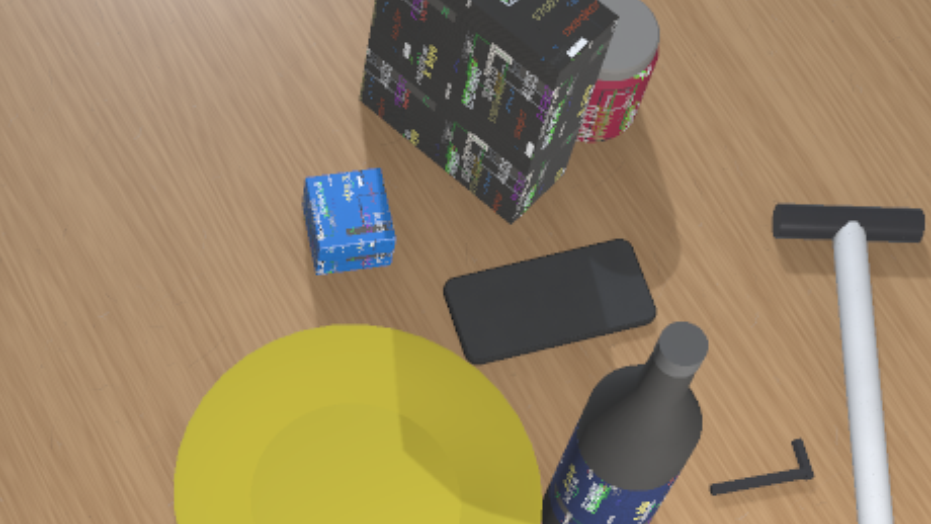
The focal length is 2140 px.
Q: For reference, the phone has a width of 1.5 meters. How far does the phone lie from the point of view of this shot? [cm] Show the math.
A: 1.5 meters can't be right, so I'll go by the picture.
True span ≈ 7.1 cm
Endpoints: (539, 258), (560, 345)
Apparent span = √((560 - 539)² + (345 - 258)²) = 89 px
Distance = focal length · true span / apparent span = 2140 · 7.1 / 89 = 170.7 cm
